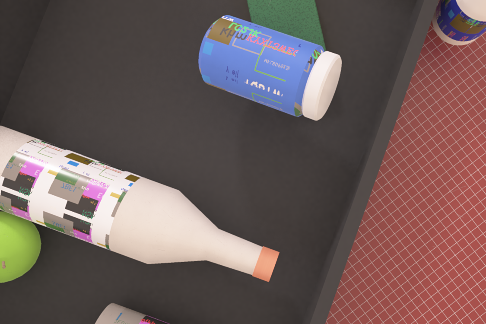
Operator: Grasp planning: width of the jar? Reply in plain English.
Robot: 2.5 inches wide.
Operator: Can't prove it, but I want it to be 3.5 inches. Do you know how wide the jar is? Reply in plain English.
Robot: About 2.5 inches.
